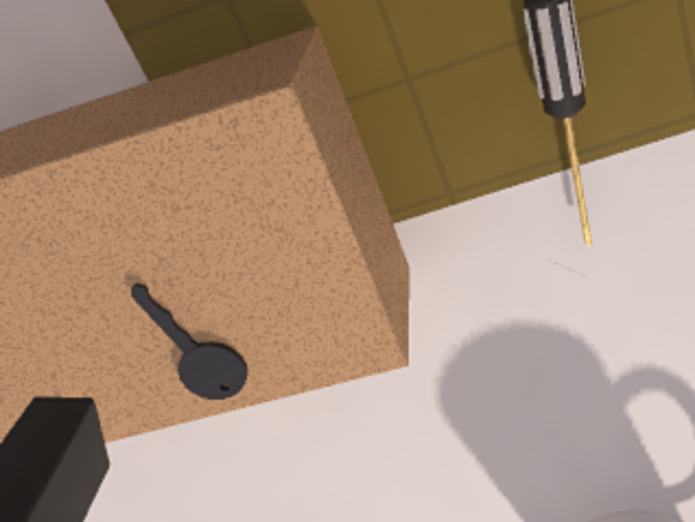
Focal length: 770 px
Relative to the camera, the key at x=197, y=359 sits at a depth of 30 cm.
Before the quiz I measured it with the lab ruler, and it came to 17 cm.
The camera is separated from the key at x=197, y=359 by 17 cm.
